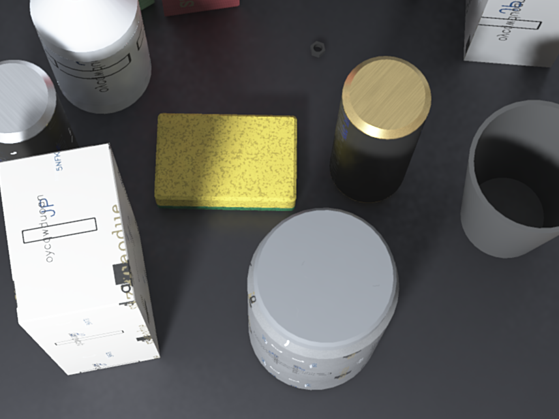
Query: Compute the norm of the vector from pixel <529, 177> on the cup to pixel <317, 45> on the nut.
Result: 17.8cm
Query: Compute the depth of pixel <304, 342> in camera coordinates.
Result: 64.6cm
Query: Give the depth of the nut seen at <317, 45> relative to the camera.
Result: 85.1cm
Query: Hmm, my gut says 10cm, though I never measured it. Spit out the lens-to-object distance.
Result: 85.1cm
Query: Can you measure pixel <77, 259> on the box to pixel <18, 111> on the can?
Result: 11.5cm
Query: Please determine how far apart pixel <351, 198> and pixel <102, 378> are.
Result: 20.9cm
